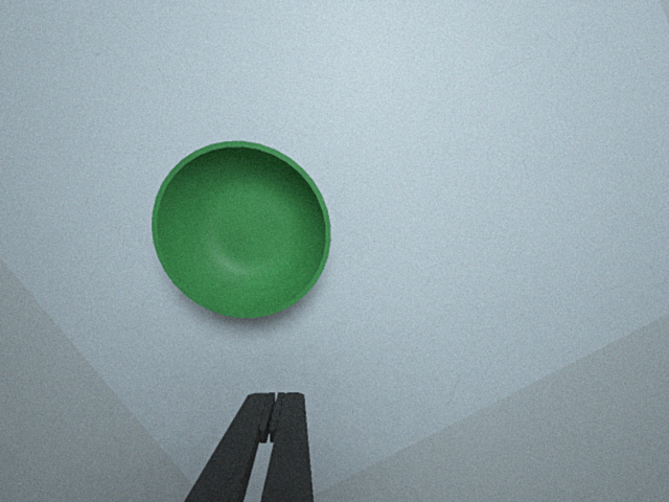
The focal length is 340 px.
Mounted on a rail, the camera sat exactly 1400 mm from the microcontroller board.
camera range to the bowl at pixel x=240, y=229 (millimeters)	218
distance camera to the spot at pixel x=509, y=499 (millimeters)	269
